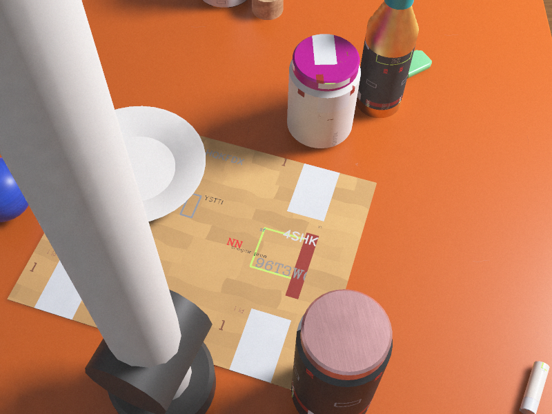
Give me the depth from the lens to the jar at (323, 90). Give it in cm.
72.3
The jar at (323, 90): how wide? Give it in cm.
7.2
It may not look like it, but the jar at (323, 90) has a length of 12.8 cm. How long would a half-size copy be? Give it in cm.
6.4
